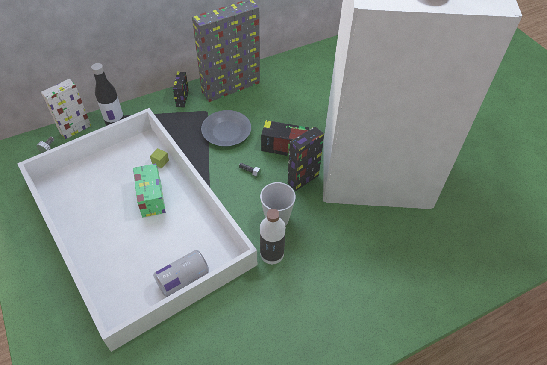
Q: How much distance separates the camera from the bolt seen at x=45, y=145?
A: 149.3 centimetres.
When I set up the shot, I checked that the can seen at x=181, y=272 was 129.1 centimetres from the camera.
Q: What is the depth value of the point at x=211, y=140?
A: 164.6 centimetres.
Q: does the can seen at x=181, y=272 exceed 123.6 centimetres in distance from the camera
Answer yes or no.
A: Yes.
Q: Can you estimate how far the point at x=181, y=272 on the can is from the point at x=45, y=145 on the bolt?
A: 67.3 centimetres.
